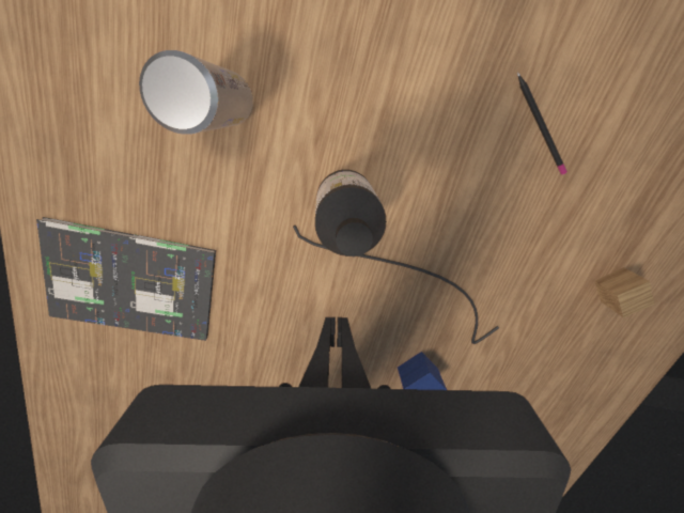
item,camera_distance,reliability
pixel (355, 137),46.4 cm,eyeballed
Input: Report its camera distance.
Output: Approximately 37.3 cm
